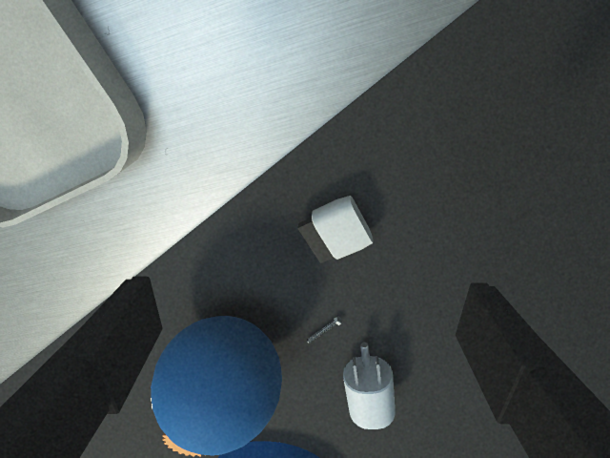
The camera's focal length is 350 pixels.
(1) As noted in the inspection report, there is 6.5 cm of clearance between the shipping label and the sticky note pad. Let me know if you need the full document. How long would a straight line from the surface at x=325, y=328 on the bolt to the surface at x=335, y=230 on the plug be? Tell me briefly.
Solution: Looks like 7.4 cm.
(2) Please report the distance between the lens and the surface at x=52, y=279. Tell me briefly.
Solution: Roughly 20.3 cm.
